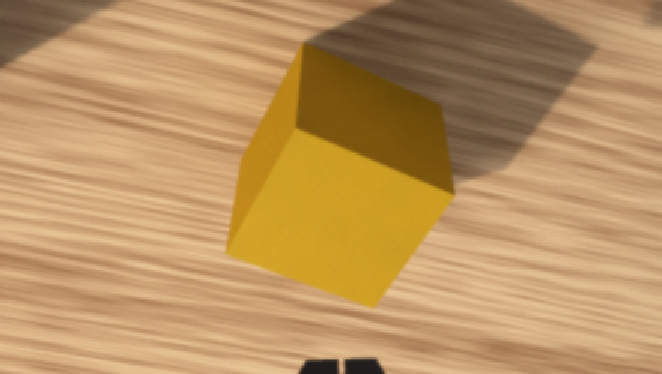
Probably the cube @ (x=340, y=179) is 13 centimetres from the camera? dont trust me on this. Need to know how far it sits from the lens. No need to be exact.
Around 15 centimetres
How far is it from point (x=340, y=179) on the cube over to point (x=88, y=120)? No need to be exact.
Around 6 centimetres
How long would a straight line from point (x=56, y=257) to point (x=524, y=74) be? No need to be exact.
Around 11 centimetres
